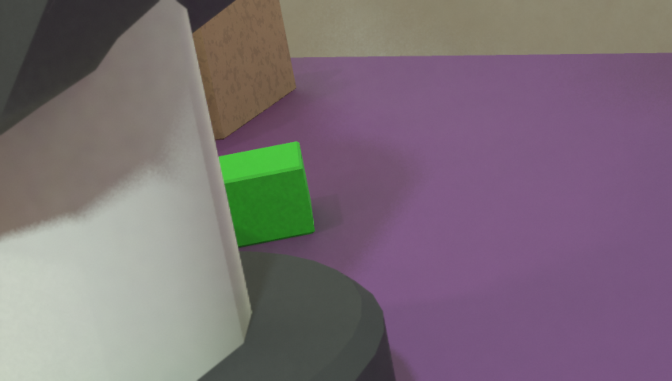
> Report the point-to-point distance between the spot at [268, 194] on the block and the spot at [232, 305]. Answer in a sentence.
The straight-line distance between the spot at [268, 194] on the block and the spot at [232, 305] is 185 millimetres.
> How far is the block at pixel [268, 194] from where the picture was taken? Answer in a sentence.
The range from the camera to the block at pixel [268, 194] is 450 millimetres.
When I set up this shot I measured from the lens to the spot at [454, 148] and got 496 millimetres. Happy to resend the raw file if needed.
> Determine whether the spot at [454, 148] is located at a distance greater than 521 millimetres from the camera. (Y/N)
N.
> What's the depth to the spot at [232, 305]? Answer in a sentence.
Along the camera's viewing axis, the spot at [232, 305] is 248 millimetres out.
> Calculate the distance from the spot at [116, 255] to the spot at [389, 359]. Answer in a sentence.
A straight line from the spot at [116, 255] to the spot at [389, 359] would be 61 millimetres long.
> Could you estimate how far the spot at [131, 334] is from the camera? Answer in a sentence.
The spot at [131, 334] is at a depth of 229 millimetres.
